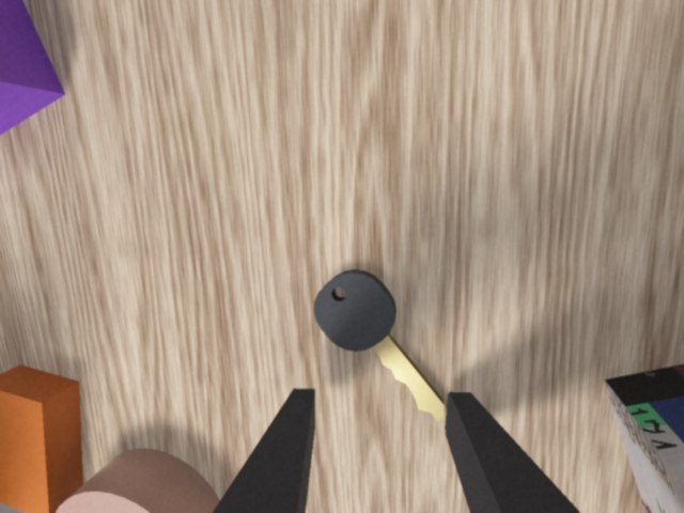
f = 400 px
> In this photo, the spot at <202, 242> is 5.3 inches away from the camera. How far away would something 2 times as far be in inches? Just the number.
10.6
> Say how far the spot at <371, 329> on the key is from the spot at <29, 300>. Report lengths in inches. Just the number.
5.4
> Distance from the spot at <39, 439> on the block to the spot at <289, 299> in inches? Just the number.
4.4
